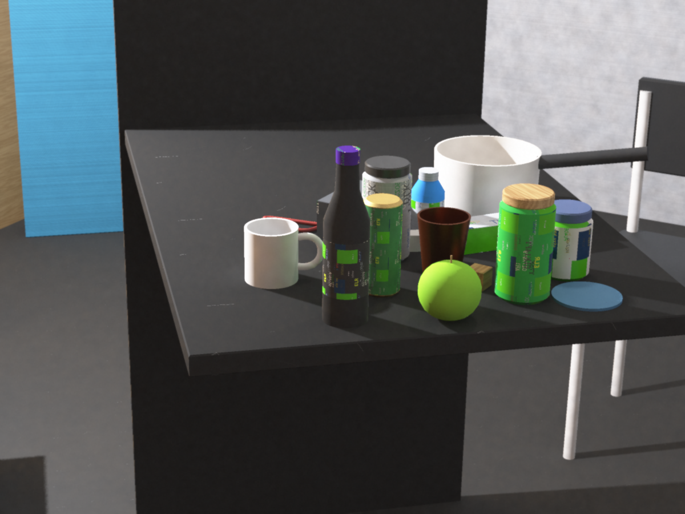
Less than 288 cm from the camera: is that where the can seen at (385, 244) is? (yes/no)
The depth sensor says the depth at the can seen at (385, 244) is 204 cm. yes
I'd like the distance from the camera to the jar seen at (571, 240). 212 cm
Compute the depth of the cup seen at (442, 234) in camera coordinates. 210 cm
